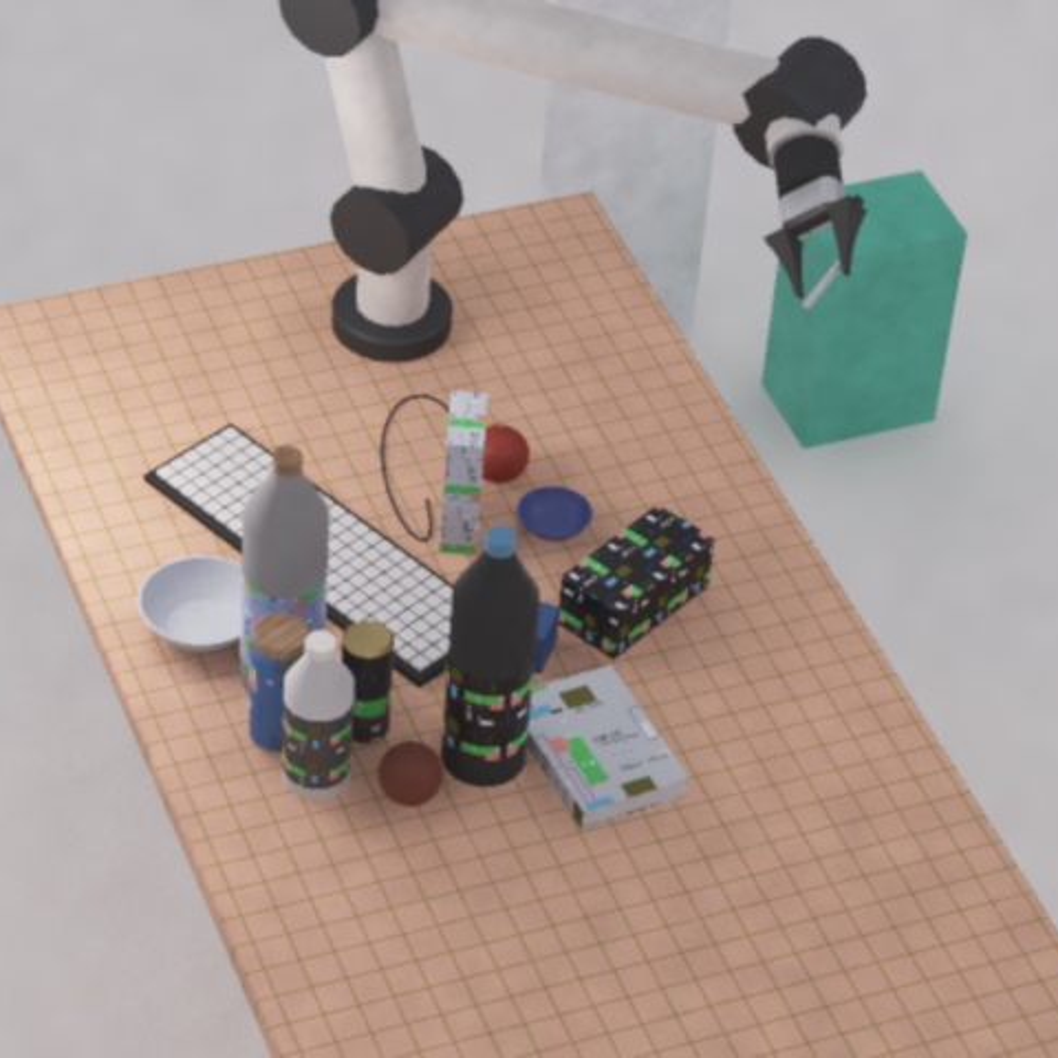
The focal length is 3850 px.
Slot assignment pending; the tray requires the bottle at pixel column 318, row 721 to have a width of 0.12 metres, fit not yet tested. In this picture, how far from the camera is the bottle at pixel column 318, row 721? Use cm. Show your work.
Actual size ≈ 6.6 cm
Endpoints: (285, 713), (352, 716)
Apparent size = √((352 − 285)² + (716 − 713)²) = 67 px
Distance = focal length × actual size ÷ apparent size = 3850 × 6.6 ÷ 67 = 379.3 cm
